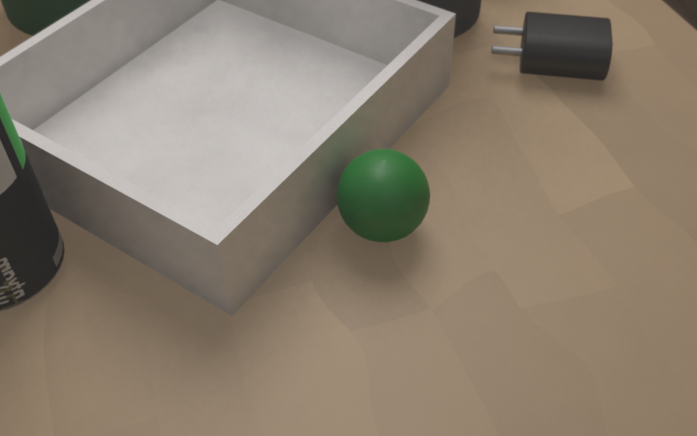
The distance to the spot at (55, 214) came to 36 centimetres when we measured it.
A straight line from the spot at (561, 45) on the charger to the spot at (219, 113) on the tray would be 17.7 centimetres long.
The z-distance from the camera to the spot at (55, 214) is 36 centimetres.
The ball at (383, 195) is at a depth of 31.7 centimetres.
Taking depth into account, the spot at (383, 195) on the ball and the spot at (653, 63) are 20.1 centimetres apart.
